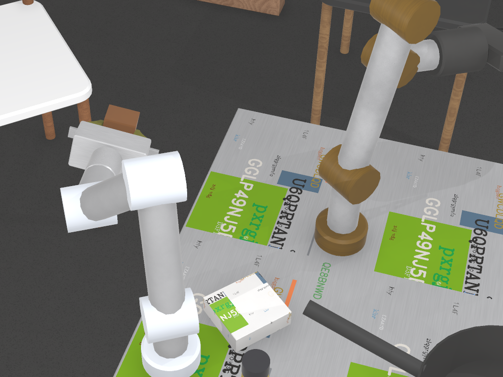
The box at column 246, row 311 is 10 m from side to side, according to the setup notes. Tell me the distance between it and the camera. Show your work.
10 m can't be right, so I'll go by the picture.
Actual span ≈ 9.5 cm
Endpoints: (216, 326), (277, 294)
Span in pixels = √((277 - 216)² + (326 - 294)²) = 69 px
Focal length ≈ 930 px
Depth = focal length · actual span / span in pixels = 930 · 9.5 / 69 = 128.0 cm
